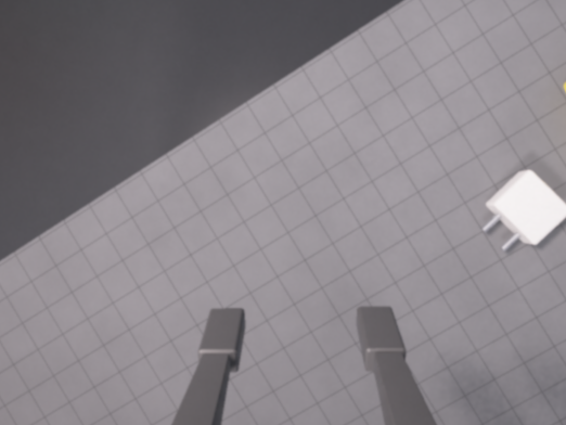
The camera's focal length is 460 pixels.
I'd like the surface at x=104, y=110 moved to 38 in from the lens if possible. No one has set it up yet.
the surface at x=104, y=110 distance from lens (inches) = 42.7
